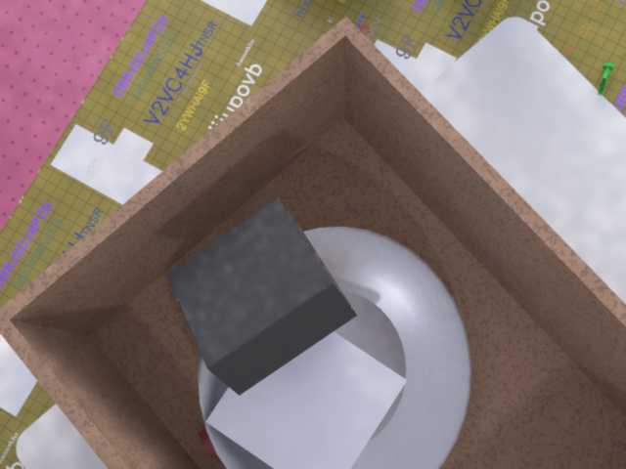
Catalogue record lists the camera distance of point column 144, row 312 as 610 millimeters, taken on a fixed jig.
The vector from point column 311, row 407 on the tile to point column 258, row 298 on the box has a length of 92 millimeters.
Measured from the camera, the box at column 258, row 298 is 452 millimeters away.
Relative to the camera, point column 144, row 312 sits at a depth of 610 millimeters.
